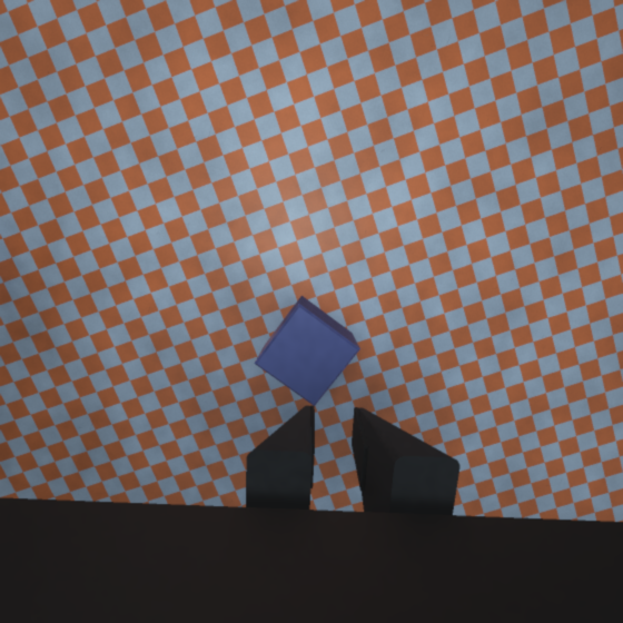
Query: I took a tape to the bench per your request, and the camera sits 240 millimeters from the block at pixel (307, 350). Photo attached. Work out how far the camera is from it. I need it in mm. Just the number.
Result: 240
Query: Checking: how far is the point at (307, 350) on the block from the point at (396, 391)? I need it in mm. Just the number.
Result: 111
